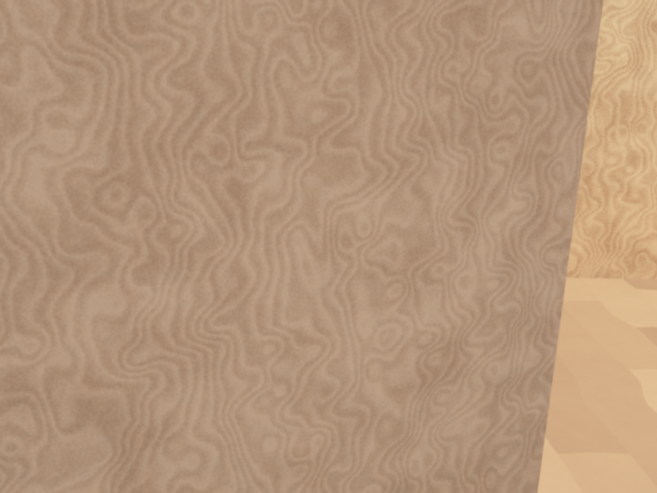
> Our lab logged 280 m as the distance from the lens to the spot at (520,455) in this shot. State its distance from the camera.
About 278 mm, going by the photo. Is 280 m a typo?
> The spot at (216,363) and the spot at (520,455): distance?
about 117 mm
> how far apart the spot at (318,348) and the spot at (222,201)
about 49 mm
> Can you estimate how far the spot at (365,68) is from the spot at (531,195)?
about 69 mm
